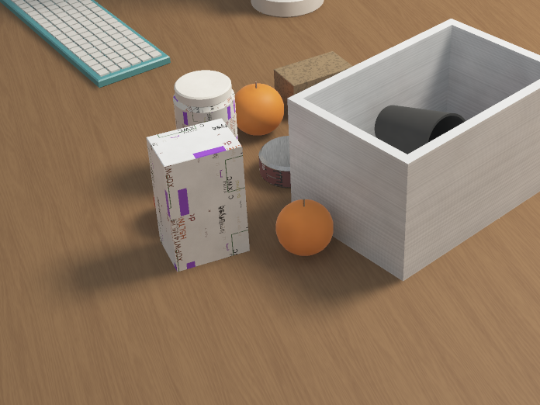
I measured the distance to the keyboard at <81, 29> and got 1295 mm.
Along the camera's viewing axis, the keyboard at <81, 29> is 1295 mm out.
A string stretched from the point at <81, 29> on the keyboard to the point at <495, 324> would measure 679 mm.
